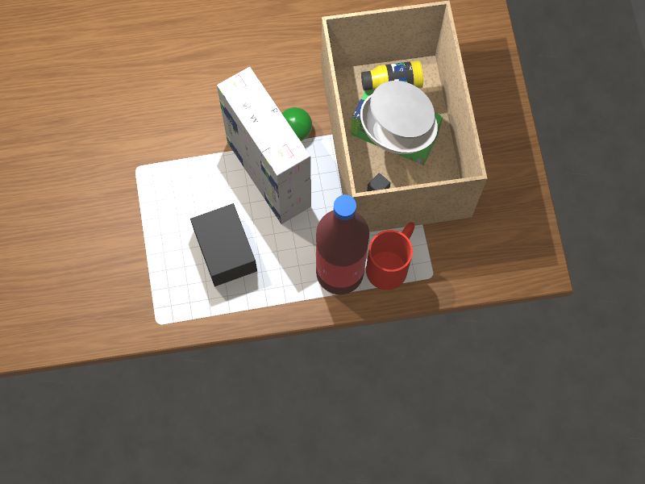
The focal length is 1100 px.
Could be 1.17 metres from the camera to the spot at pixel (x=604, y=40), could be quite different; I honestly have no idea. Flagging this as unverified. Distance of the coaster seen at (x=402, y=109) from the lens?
approximately 1.7 metres

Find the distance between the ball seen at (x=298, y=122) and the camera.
approximately 1.76 metres

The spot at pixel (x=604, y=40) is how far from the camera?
approximately 2.61 metres

